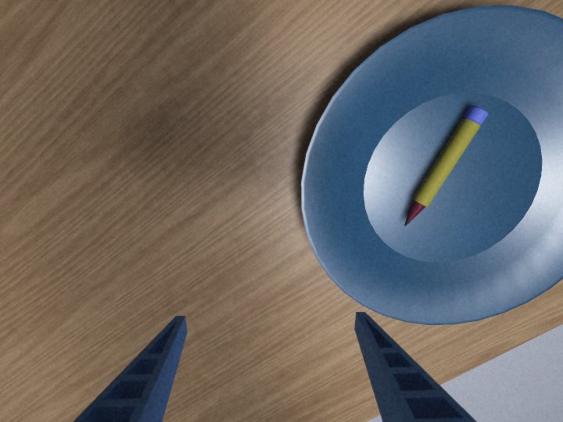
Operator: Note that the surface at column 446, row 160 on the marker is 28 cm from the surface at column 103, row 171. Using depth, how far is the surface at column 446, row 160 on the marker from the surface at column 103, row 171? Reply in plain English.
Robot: I get 28 cm.
